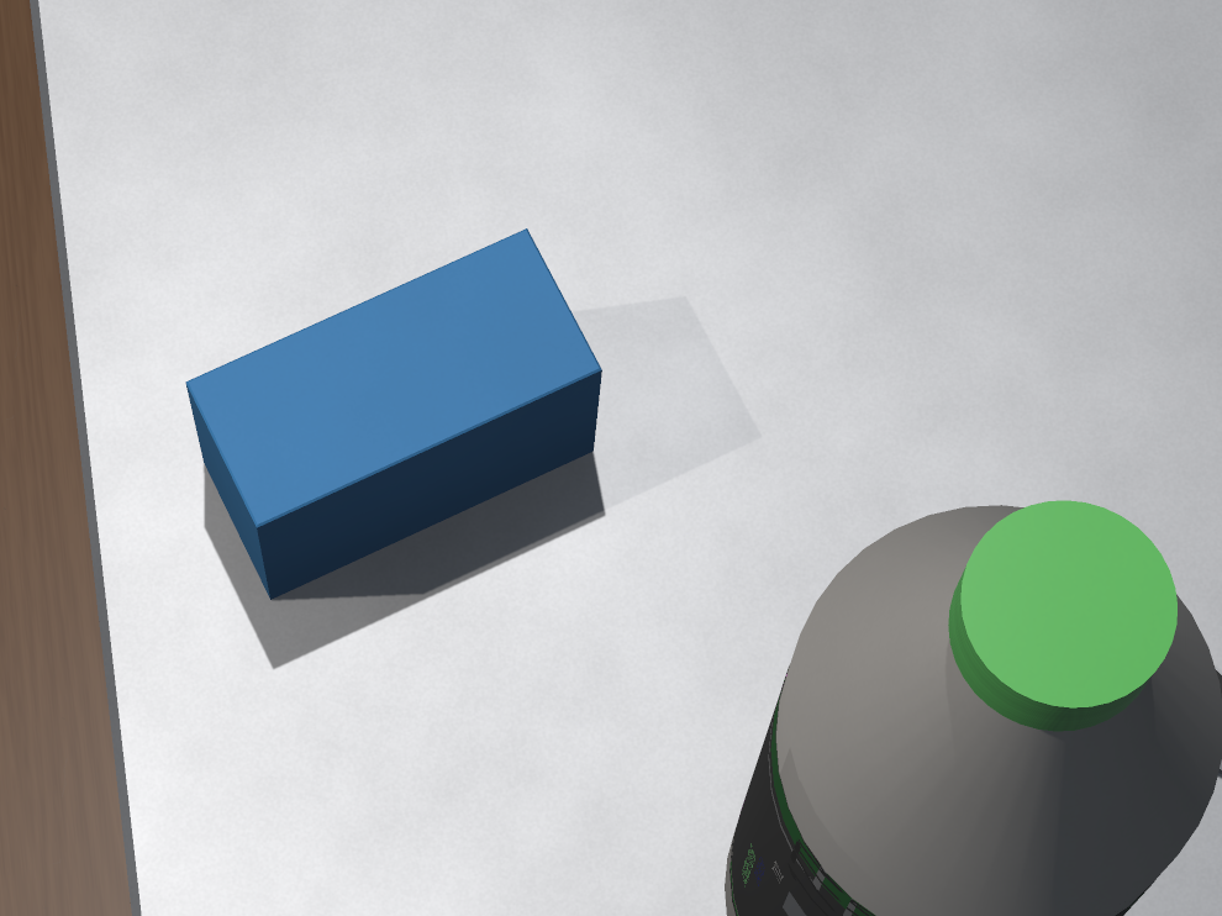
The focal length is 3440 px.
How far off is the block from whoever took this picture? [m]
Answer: 0.644
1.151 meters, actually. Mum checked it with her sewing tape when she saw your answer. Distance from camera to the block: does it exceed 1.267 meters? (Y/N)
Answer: N.
